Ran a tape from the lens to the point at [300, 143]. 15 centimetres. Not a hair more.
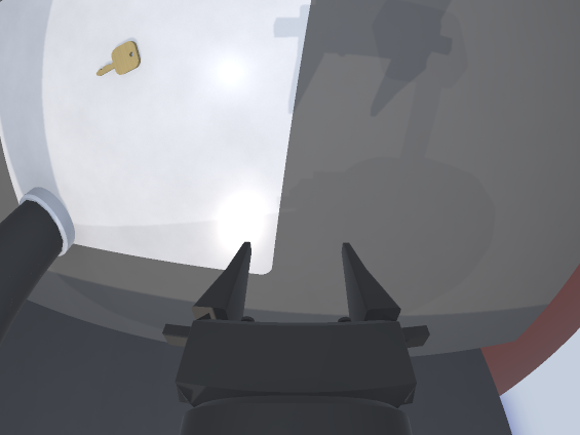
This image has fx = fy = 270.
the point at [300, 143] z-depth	15 centimetres.
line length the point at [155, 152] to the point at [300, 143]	9 centimetres.
